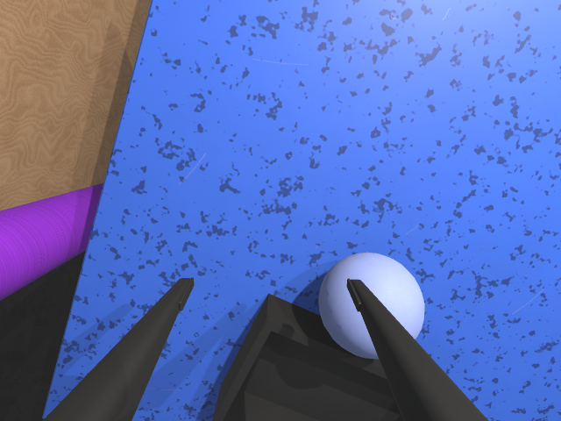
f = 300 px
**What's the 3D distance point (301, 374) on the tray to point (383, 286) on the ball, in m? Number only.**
0.128

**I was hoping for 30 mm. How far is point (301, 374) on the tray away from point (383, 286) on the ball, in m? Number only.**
0.128

